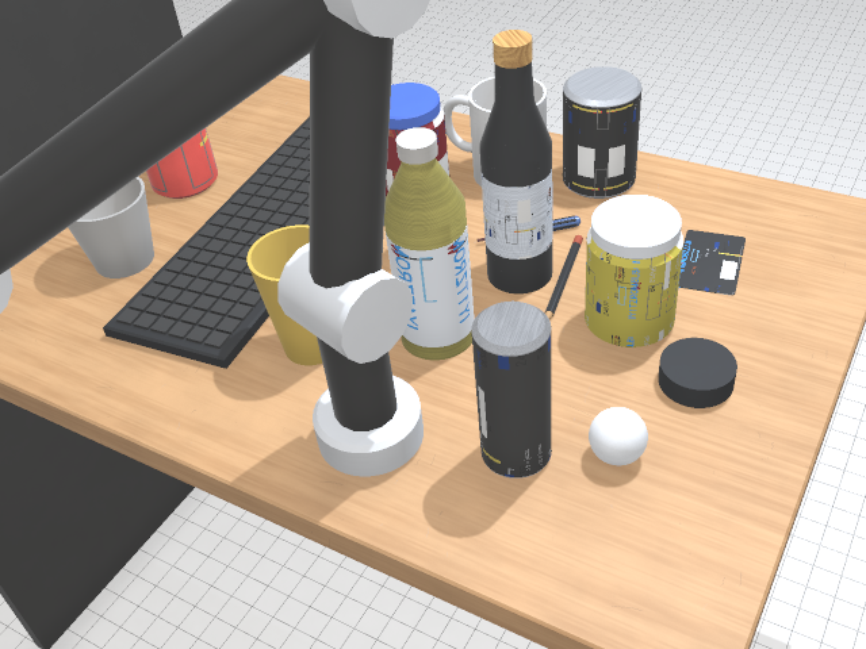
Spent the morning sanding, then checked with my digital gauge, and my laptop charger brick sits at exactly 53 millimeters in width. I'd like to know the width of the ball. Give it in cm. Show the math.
Depth: about 69.1 cm
Endpoints: (589, 436), (647, 436)
Size in pixels = 647 - 589 = 58 px
Focal length: about 960 px
Physical size = depth * size in pixels / focal length = 69.1 * 58 / 960 = 4.2 cm
